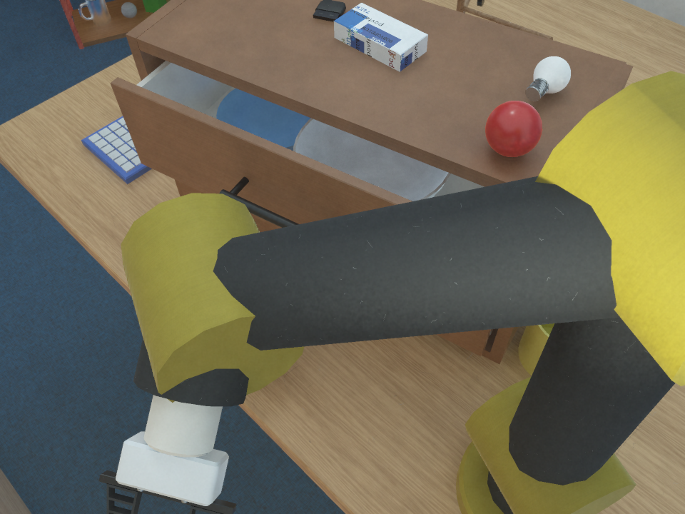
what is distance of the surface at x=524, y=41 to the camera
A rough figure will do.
70 cm
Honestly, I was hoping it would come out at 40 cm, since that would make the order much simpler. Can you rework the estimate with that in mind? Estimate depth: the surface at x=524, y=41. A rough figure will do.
70 cm
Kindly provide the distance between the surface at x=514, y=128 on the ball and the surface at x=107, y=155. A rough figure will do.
71 cm
